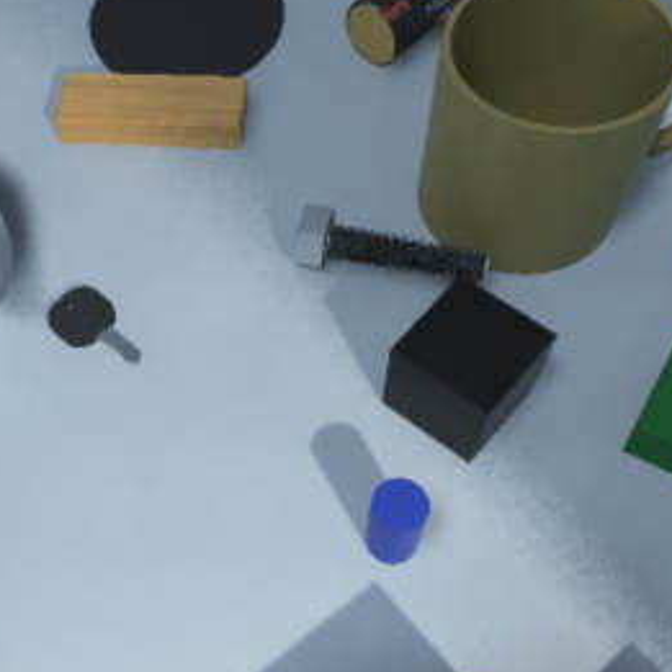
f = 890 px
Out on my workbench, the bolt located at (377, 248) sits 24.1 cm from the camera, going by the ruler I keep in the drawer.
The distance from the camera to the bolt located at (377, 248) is 24.1 cm.
